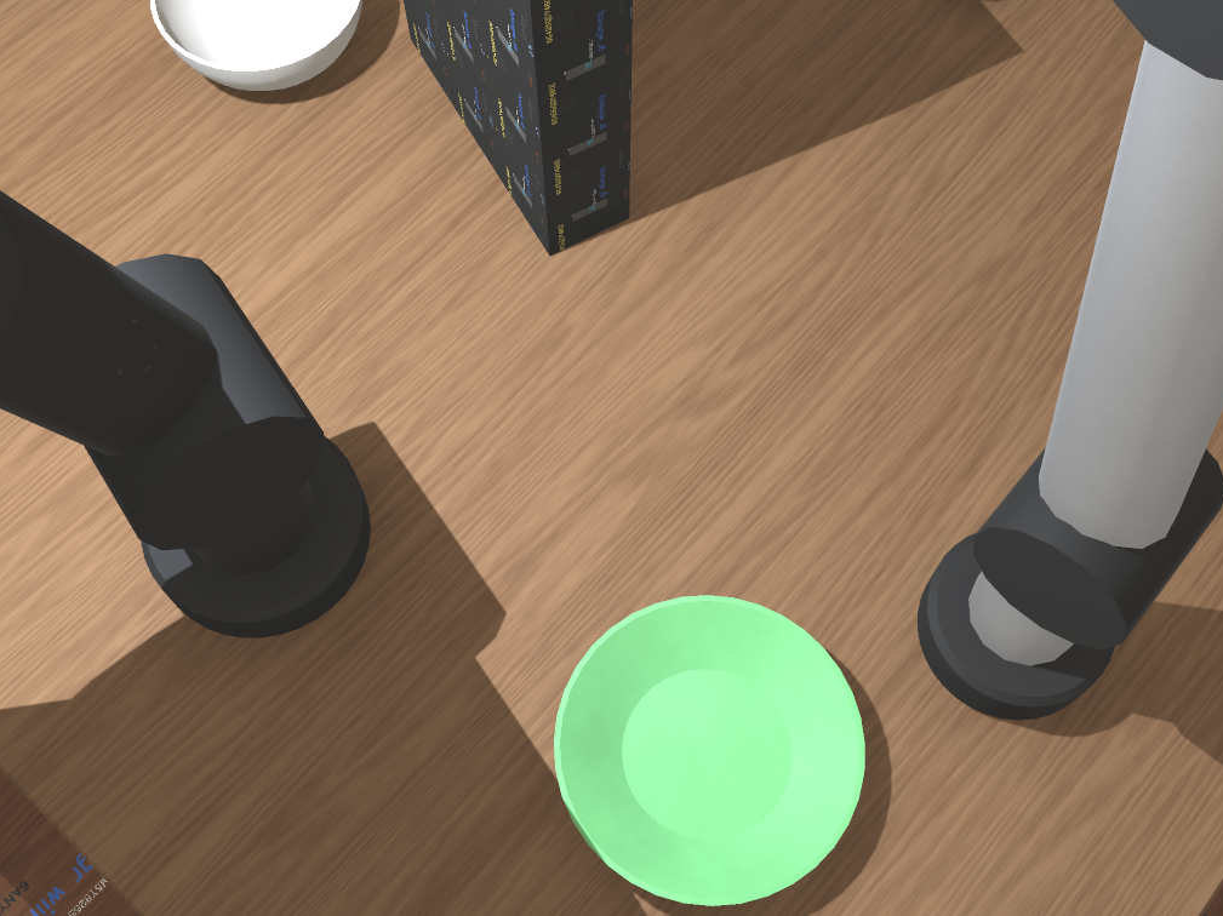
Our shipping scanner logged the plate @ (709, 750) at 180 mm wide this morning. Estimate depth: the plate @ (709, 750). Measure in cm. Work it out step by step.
Actual size = 18.0 cm (your figure)
Edges: (598, 639), (819, 860)
Size in the image = sqrt((819 - 598)**2 + (860 - 639)**2) = 313 px
Focal length ~ 1420 px
Depth = focal length * actual size / size in the image = 1420 * 18.0 / 313 = 81.7 cm
